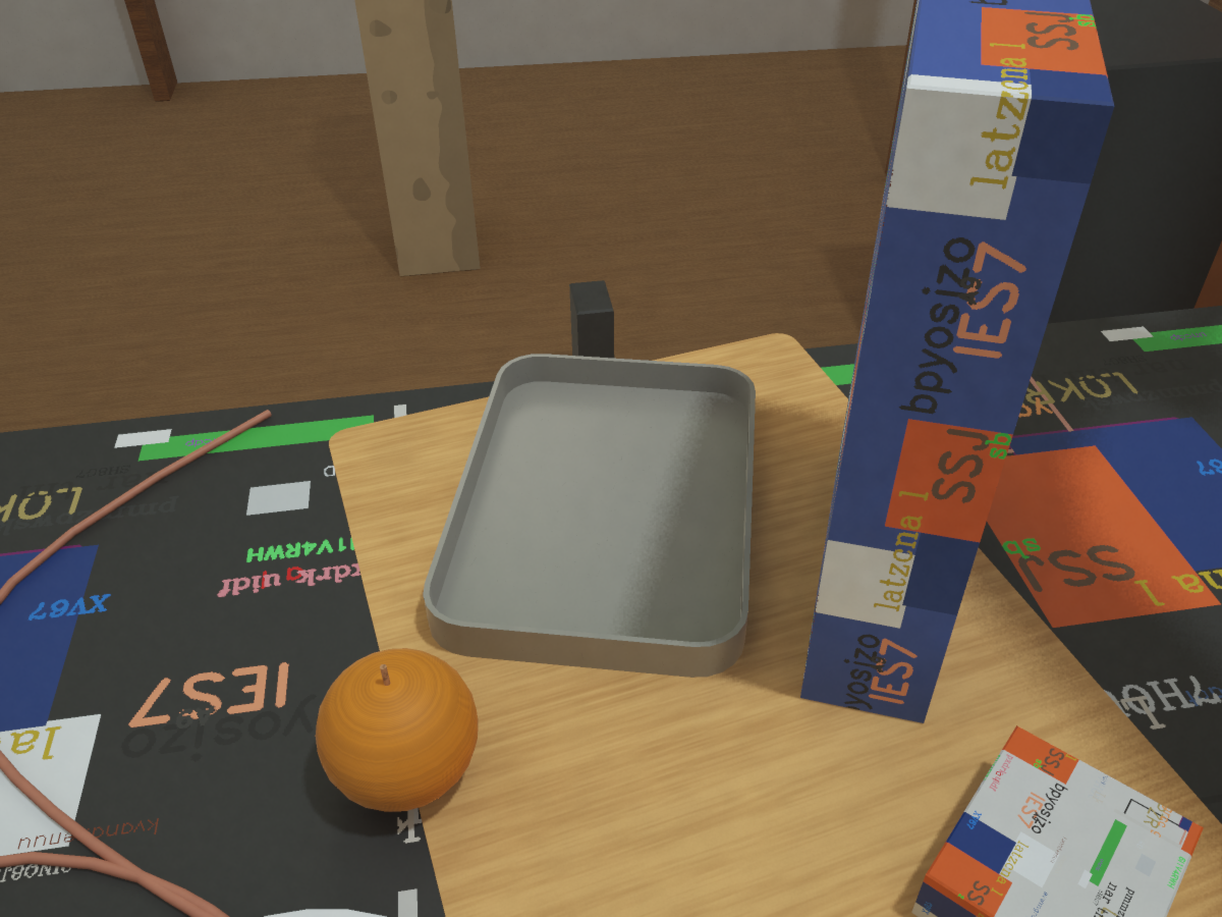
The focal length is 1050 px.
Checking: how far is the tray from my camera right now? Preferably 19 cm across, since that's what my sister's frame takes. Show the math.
Real size ≈ 15.5 cm
Edge pixels: (454, 498), (750, 525)
Size in the image = √((750 - 454)² + (525 - 498)²) = 297 px
Depth = focal length × real size / size in the image = 1050 × 15.5 / 297 = 54.8 cm
